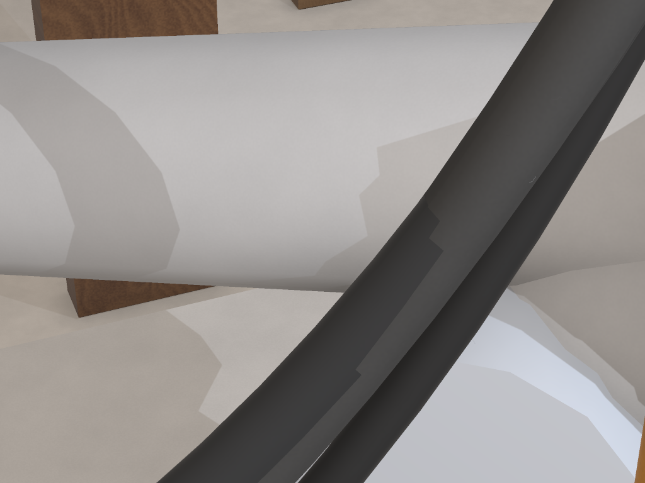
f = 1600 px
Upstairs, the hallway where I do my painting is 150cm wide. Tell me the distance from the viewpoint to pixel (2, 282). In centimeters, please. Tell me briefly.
Estimated at 223.6cm.

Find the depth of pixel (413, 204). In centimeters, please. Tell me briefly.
Roughly 42.7cm from the viewpoint.

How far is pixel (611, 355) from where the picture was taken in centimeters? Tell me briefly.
Roughly 41.5cm.

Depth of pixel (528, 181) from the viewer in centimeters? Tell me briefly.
Depth: 25cm.

